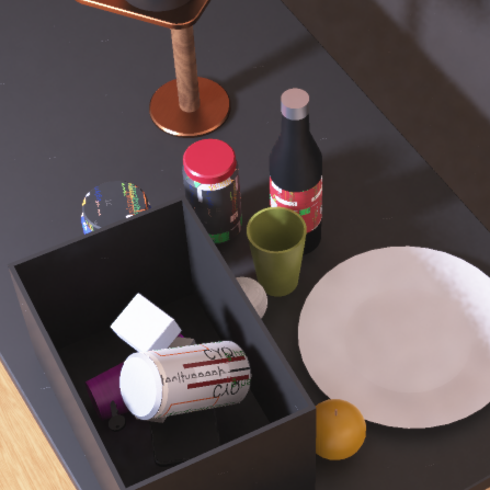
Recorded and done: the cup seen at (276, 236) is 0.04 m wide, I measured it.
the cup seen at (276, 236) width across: 0.04 m
